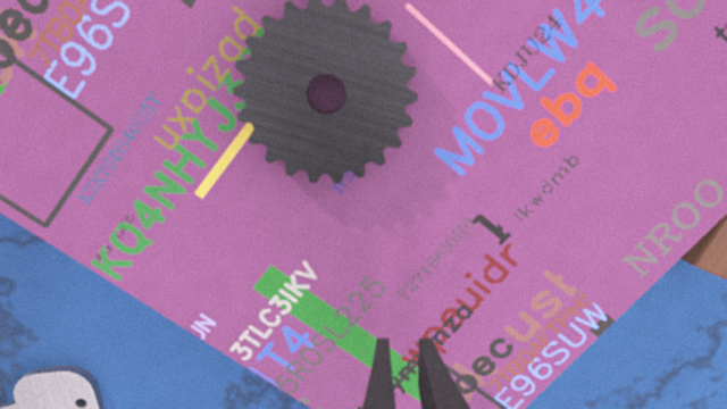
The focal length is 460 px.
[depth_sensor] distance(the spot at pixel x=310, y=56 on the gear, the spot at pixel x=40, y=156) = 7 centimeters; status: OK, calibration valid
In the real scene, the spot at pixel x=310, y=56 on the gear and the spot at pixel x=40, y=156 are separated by 7 centimeters, point to point.
